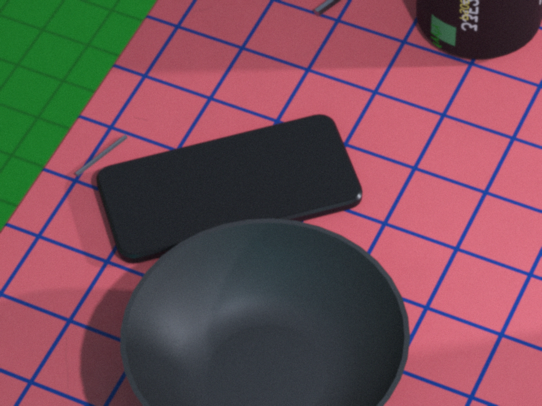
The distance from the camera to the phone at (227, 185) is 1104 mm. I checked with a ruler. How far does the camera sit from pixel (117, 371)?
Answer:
1043 mm.
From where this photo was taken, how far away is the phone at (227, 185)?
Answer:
1104 mm.
